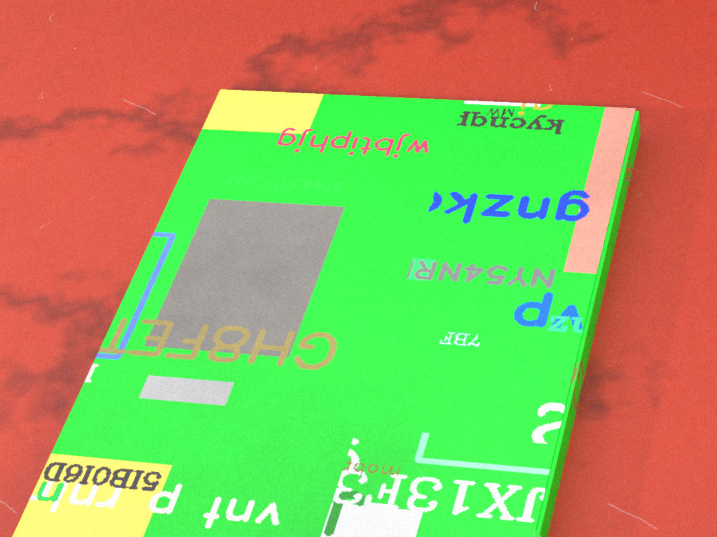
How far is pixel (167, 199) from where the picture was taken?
627 millimetres
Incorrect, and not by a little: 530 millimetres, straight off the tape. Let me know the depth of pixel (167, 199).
530 millimetres
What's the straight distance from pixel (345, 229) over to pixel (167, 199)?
55 millimetres
